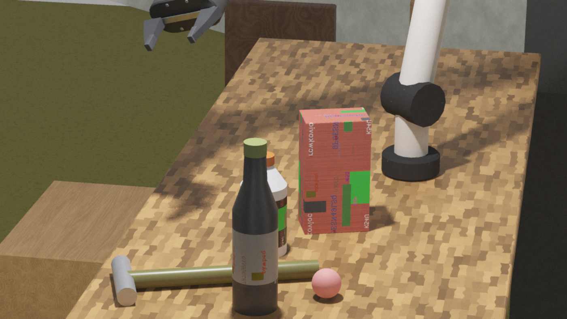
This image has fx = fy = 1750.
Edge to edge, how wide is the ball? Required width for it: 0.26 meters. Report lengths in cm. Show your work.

Depth ≈ 231.6 cm
Edge pixels: (311, 283), (341, 283)
Size in pixels = 341 - 311 = 30 px
Actual size = depth × size in pixels / focal length = 231.6 × 30 / 1750 = 4.0 cm
